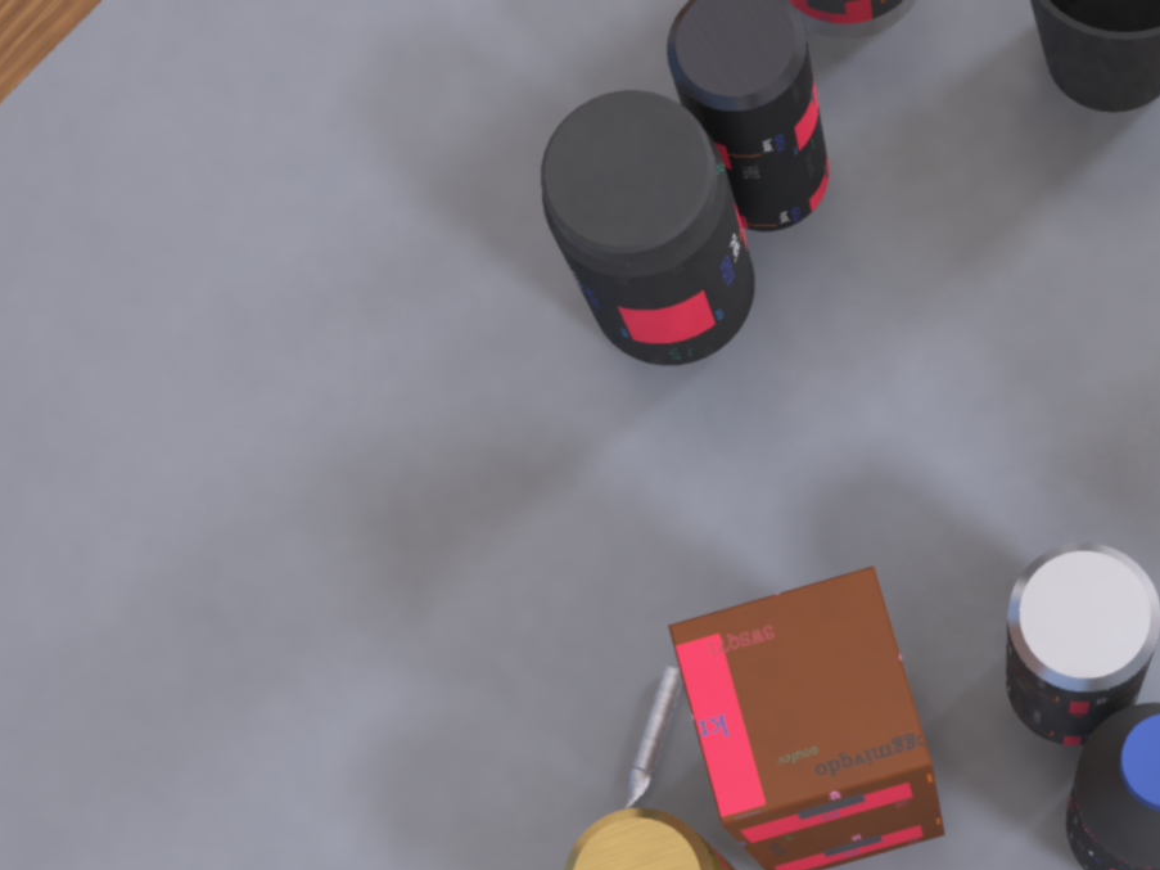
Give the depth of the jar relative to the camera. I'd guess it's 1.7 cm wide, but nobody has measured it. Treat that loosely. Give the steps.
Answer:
True size ≈ 6.8 cm
Edges: (569, 267), (730, 187)
Apparent size = √((730 − 569)² + (267 − 187)²) = 180 px
Focal length ≈ 2350 px
Depth = focal length × true size / apparent size = 2350 × 6.8 / 180 = 88.8 cm
